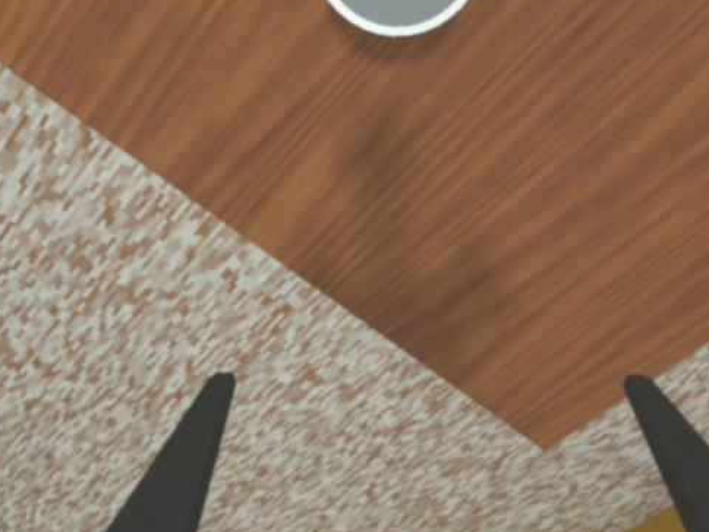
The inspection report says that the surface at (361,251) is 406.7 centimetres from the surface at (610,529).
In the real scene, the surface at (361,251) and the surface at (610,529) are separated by 406.7 centimetres, point to point.
